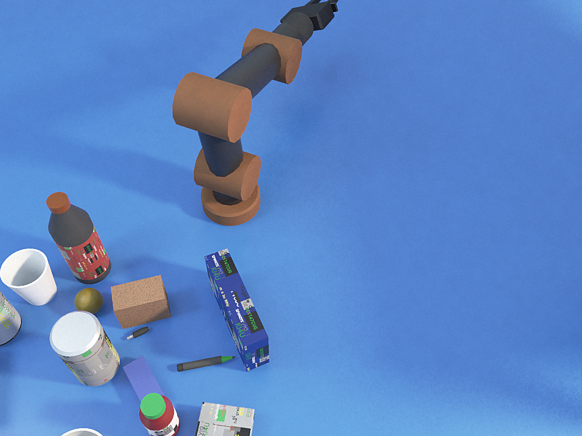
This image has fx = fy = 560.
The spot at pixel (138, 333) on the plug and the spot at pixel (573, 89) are 104 cm apart.
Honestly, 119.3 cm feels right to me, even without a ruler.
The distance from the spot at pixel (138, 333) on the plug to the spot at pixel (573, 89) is 104 cm.
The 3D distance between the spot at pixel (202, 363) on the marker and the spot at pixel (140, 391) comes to 9.6 cm.
